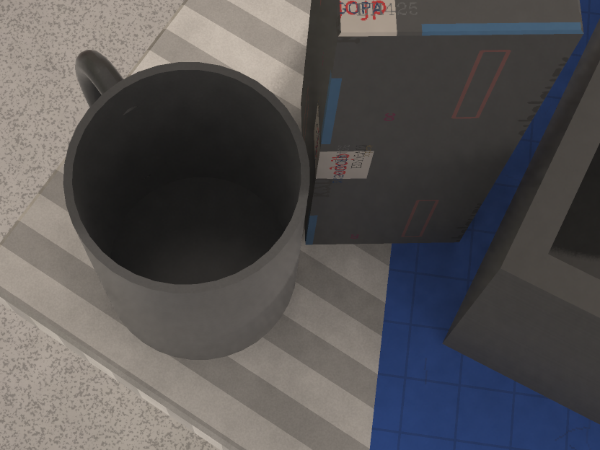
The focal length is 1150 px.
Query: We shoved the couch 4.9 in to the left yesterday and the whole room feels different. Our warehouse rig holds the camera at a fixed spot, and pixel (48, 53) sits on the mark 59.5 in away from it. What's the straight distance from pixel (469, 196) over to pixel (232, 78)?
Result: 4.6 in
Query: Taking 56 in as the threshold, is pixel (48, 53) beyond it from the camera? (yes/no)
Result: yes
